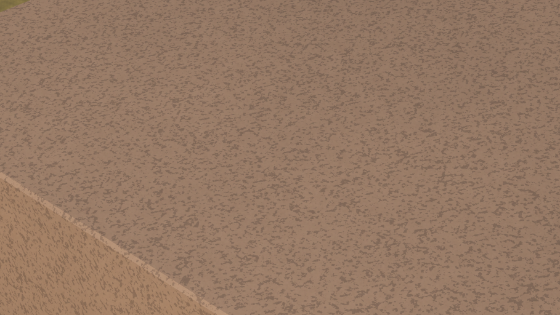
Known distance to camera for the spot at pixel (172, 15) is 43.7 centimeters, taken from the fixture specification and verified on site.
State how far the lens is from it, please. 43.7 centimeters
